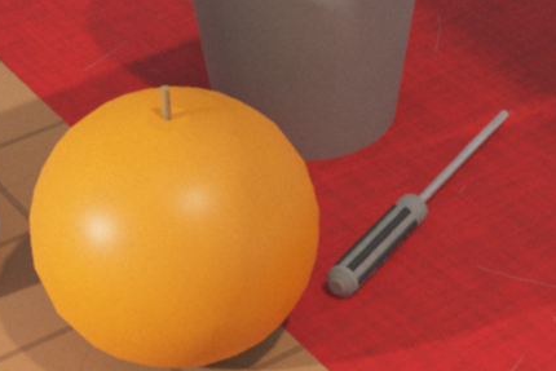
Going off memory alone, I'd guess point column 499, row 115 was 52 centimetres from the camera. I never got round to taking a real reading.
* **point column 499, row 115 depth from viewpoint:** 63 centimetres
